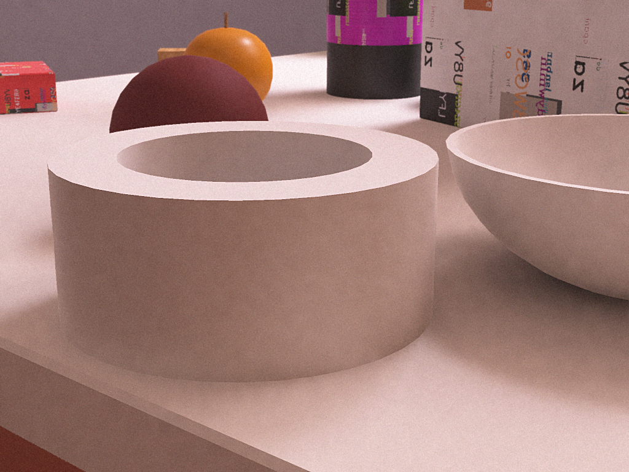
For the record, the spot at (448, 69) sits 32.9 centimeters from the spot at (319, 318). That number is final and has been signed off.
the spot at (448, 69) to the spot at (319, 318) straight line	32.9 centimeters
